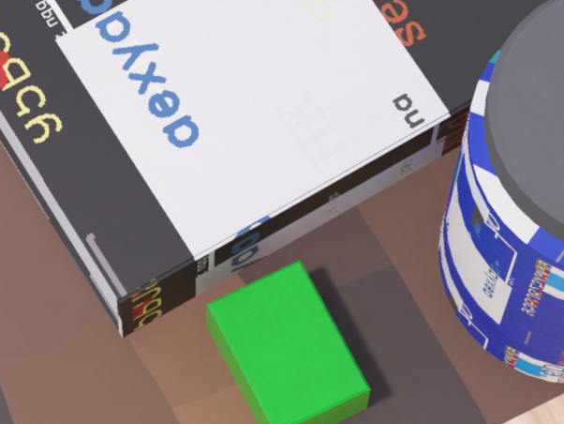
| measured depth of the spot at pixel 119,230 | 75.4 centimeters. |
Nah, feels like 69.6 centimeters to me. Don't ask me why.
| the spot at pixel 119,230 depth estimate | 75.4 centimeters. |
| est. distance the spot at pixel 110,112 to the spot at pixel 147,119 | 1.1 centimeters. |
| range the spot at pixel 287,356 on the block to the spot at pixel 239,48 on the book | 9.2 centimeters. |
